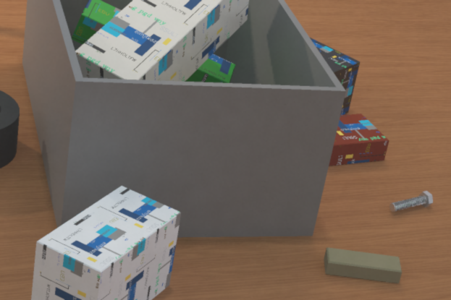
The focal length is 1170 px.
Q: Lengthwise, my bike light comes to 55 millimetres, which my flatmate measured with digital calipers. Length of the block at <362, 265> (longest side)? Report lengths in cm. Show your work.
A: Distance ≈ 115.9 cm
Edge pixels: (324, 260), (401, 270)
Span in pixels = √((401 - 324)² + (270 - 260)²) = 78 px
Actual span = distance × span in pixels / focal length = 115.9 × 78 / 1170 = 7.7 cm
